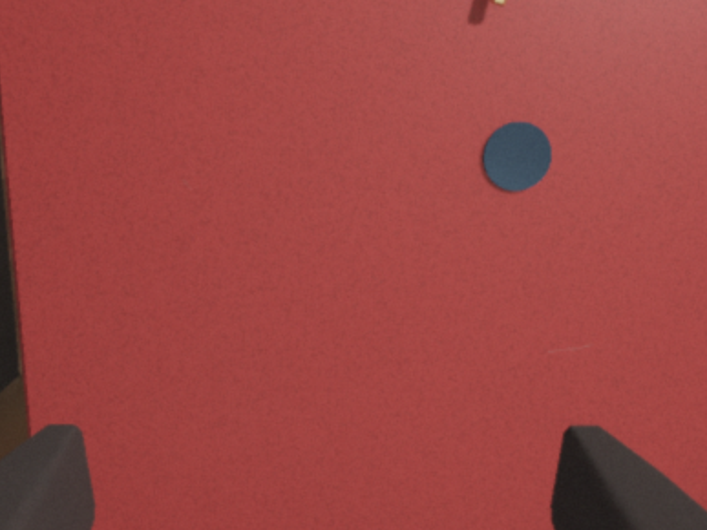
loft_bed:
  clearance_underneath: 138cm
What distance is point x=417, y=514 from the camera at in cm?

32cm.

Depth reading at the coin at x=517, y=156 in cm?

30cm.

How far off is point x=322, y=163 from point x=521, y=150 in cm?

7cm.

